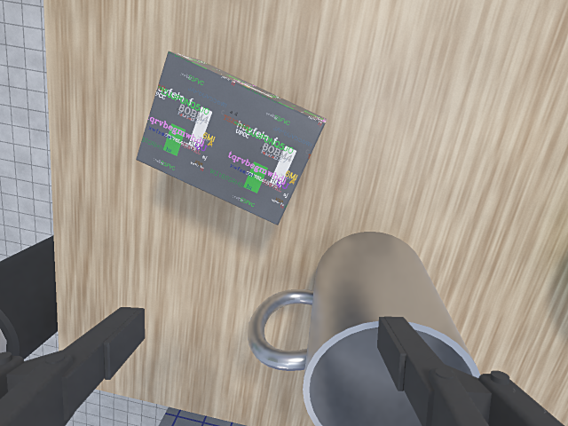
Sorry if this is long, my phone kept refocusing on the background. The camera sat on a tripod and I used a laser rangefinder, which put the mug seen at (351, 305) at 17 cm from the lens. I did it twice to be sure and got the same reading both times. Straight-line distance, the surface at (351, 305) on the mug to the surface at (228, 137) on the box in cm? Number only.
11

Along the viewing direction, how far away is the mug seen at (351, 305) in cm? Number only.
17

